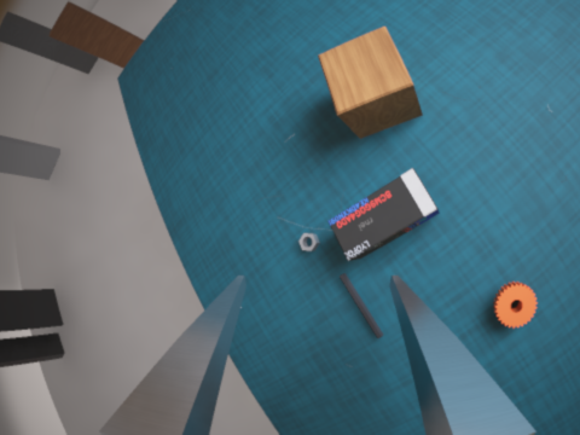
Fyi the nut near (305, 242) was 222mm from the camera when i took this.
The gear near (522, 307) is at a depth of 138mm.
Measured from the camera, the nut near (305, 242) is 222mm away.
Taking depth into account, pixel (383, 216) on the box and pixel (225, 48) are 242mm apart.
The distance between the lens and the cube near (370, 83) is 160mm.
